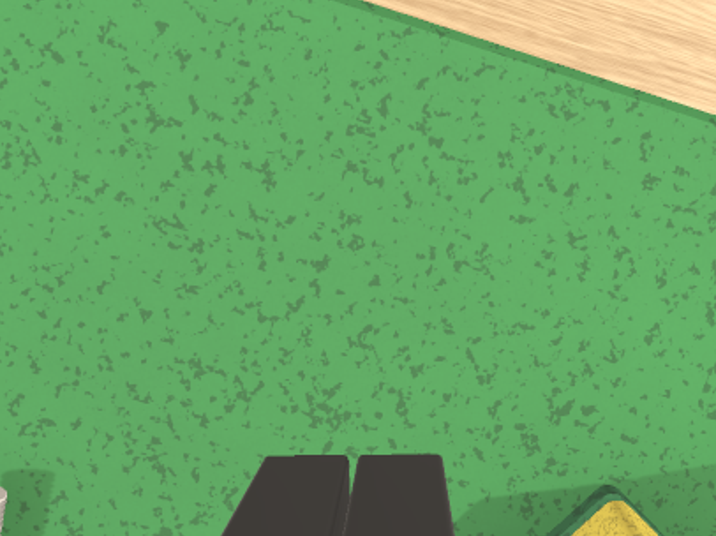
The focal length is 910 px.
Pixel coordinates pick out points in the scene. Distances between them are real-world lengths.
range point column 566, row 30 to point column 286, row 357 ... 30.2 inches
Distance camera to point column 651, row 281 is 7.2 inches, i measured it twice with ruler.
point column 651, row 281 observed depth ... 7.2 inches
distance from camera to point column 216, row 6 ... 6.8 inches
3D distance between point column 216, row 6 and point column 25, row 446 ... 3.8 inches
